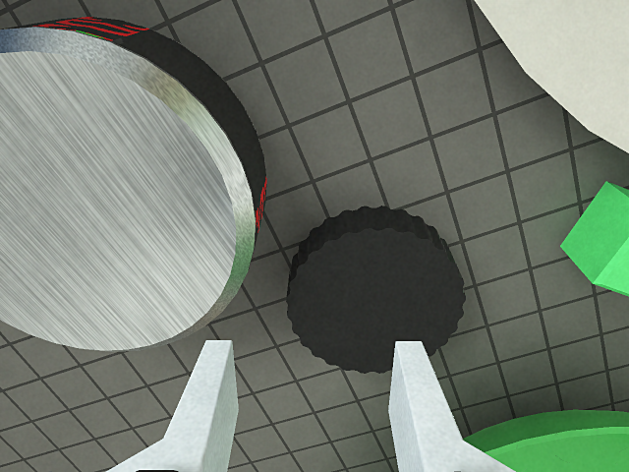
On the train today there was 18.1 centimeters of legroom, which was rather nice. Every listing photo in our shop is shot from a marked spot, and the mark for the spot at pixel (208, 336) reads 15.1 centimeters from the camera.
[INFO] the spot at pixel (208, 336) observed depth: 15.1 centimeters.
